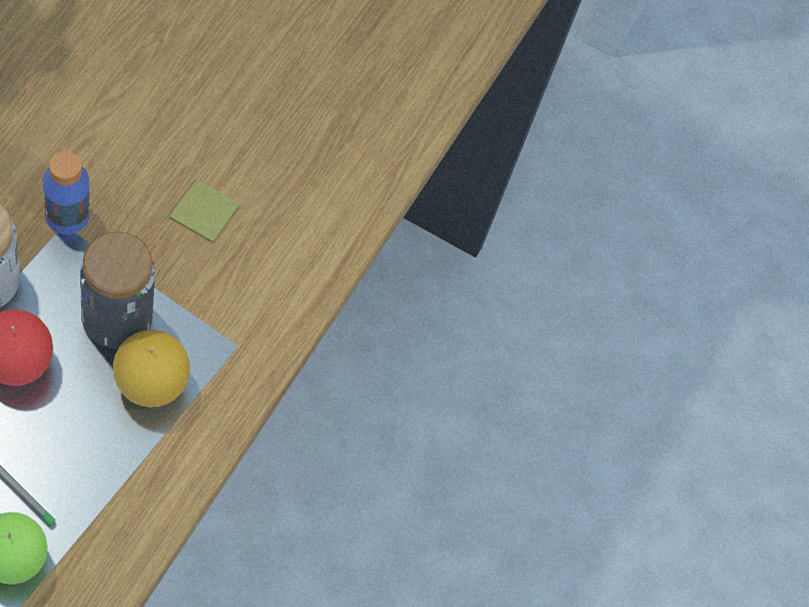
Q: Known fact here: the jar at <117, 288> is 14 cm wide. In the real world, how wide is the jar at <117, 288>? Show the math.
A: Physical size = 14.0 cm (as stated)
So the width is 14.0 cm.
